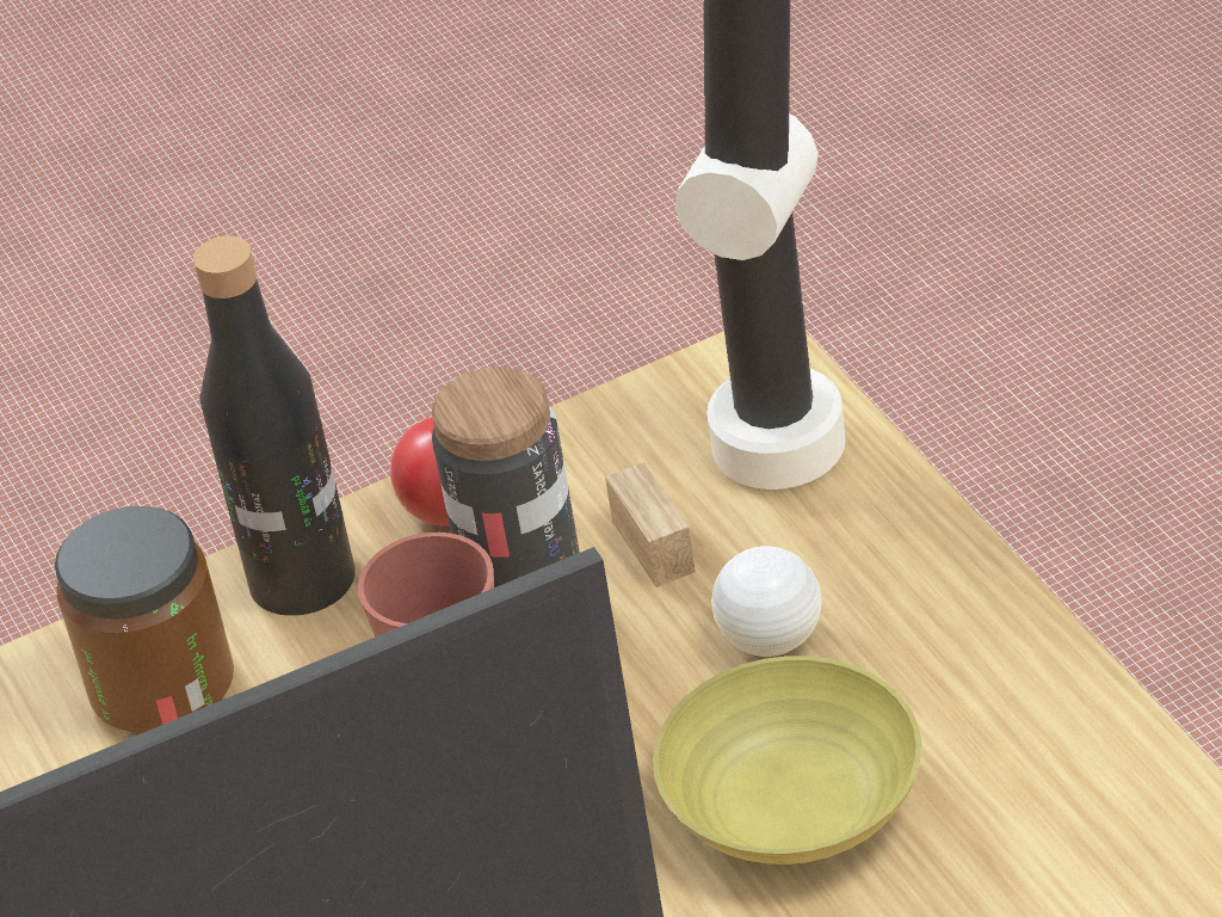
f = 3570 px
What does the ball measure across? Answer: 6 centimeters
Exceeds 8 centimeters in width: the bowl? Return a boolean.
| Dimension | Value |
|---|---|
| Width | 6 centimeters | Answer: False
